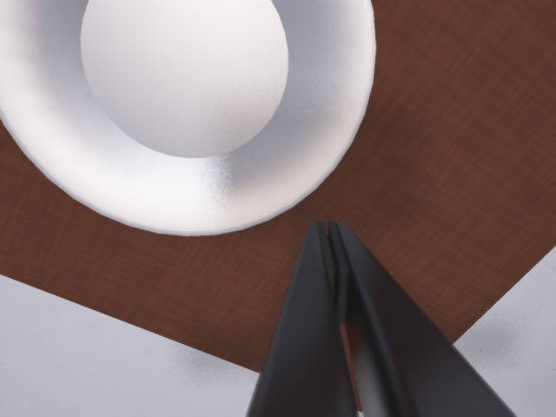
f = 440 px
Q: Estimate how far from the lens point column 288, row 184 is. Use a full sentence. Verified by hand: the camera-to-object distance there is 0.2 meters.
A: The depth of point column 288, row 184 is 0.2 meters.
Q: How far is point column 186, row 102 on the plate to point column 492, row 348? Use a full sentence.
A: The distance from point column 186, row 102 on the plate to point column 492, row 348 is 0.242 meters.
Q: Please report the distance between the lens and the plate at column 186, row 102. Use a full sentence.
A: The distance between the lens and the plate at column 186, row 102 is 0.191 meters.
